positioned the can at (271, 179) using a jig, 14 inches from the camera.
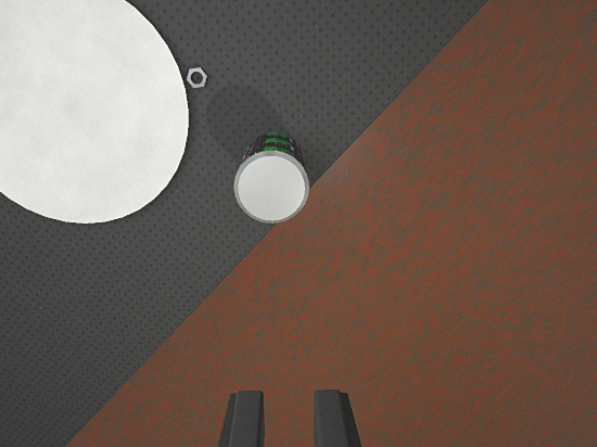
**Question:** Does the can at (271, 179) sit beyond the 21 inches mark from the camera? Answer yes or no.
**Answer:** no

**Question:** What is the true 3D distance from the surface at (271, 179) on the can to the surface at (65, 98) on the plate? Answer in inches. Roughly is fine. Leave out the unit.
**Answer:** 10

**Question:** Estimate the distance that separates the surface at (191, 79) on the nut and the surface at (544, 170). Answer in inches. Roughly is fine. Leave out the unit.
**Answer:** 54

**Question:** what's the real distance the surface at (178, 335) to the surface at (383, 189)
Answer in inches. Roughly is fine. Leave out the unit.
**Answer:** 38

